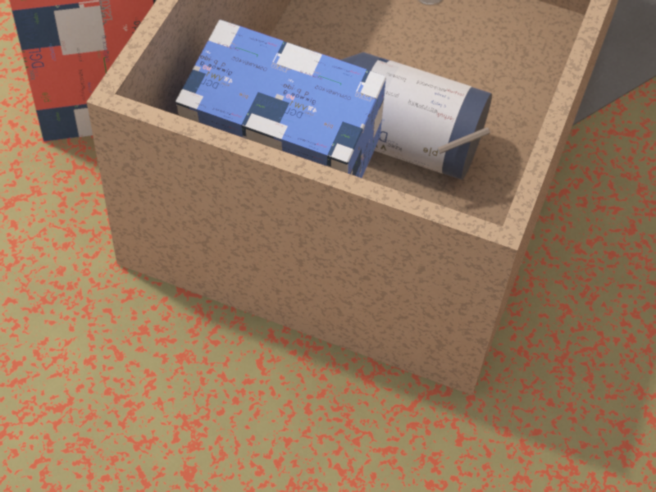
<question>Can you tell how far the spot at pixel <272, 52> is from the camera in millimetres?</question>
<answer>about 759 mm</answer>
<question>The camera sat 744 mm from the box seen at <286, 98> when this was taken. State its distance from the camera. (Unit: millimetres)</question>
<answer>744 mm</answer>
